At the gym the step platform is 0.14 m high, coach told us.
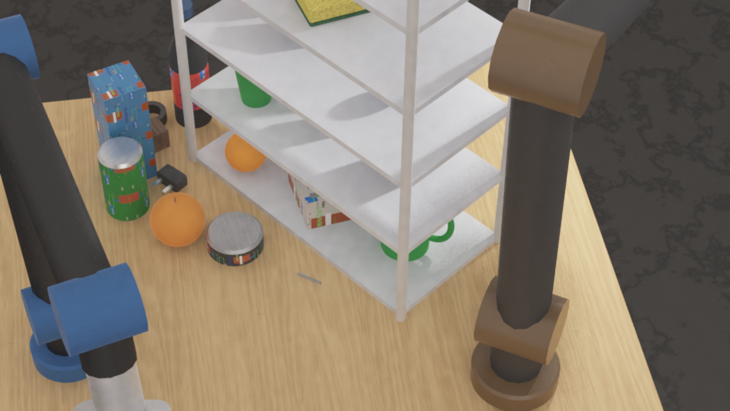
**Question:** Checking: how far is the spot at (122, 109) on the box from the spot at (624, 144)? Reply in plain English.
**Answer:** About 1.77 m, straight-line.

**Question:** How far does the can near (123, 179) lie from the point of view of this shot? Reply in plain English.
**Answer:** The camera is 2.2 m from the can near (123, 179).

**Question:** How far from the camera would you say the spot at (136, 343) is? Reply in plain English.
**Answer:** Its depth is about 2.12 m.

